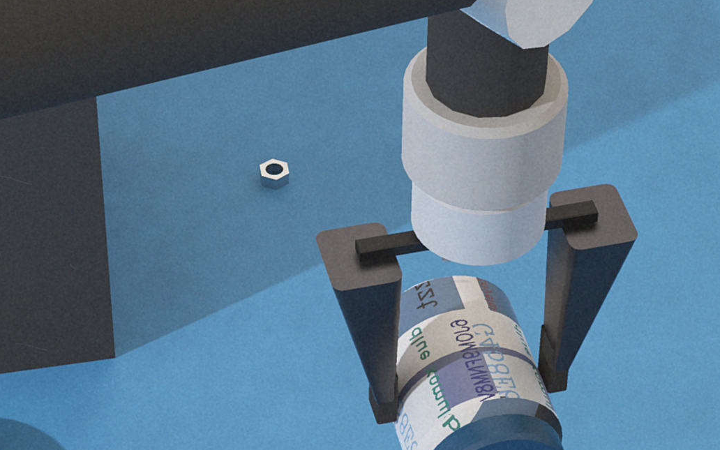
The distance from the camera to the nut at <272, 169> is 146.4 cm.
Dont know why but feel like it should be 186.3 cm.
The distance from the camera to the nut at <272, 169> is 146.4 cm.
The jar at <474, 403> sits 106 cm from the camera.
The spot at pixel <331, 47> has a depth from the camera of 155.6 cm.
